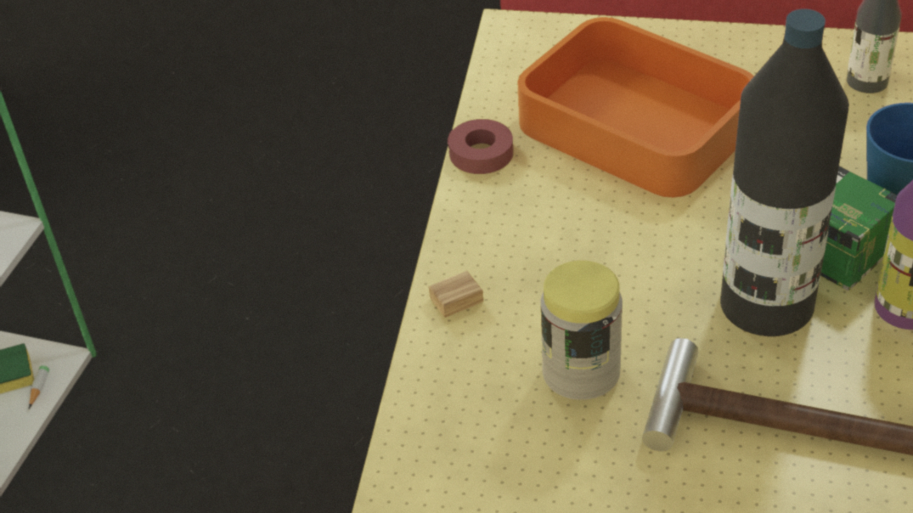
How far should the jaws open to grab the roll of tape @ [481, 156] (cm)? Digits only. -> 6.5
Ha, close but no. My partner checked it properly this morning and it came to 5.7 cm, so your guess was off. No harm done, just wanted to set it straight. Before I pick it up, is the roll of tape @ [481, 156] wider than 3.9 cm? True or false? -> True.
